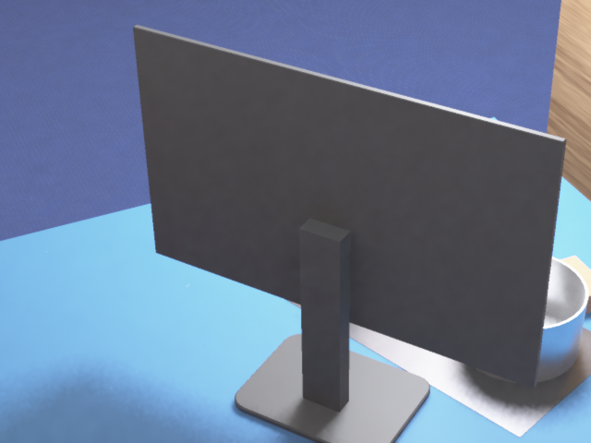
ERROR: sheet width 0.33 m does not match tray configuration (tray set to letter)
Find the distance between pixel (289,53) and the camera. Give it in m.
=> 3.92
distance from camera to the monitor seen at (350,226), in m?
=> 1.48
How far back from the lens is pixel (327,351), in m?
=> 1.57
